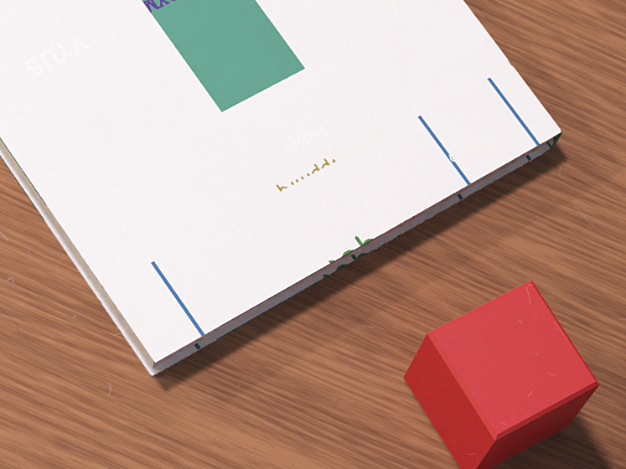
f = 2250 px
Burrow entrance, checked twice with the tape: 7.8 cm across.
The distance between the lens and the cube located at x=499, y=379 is 68.8 cm.
